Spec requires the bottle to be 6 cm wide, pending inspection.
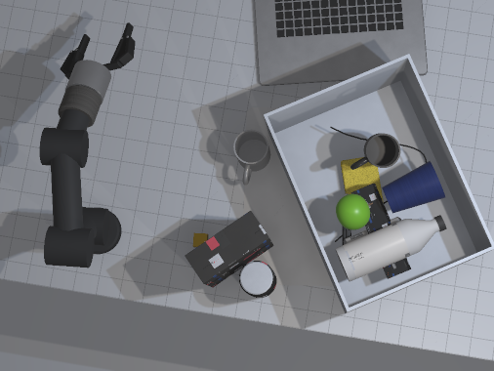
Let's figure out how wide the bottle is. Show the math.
Depth ≈ 237.7 cm
Edge pixels: (385, 226), (400, 260)
Span in the image = √((400 − 385)² + (260 − 226)²) = 37 px
Focal length ≈ 1250 px
Real span = depth × span in the image ÷ focal length = 237.7 × 37 ÷ 1250 = 7.0 cm
